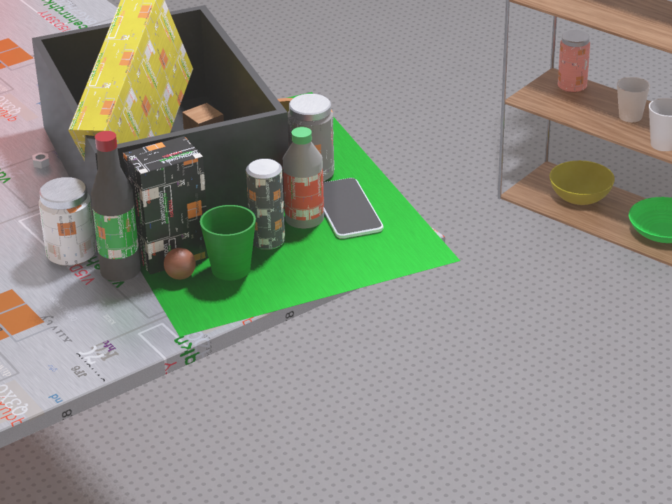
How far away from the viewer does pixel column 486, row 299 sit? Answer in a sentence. It's about 4.04 m away.
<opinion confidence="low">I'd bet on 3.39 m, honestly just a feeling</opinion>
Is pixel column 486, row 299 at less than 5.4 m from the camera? yes
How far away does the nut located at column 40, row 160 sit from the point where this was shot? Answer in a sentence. That's 2.75 m.
